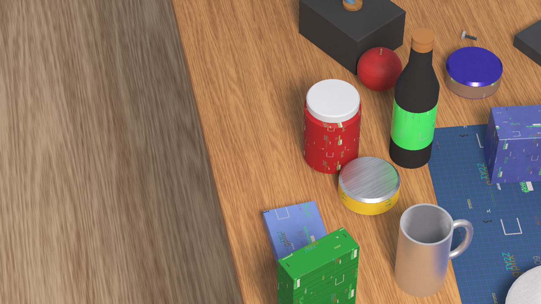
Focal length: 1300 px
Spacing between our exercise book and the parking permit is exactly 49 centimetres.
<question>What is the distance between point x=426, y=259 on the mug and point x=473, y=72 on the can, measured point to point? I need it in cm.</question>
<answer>About 40 centimetres</answer>
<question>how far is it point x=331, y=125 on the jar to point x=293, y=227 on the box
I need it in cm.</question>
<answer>About 15 centimetres</answer>
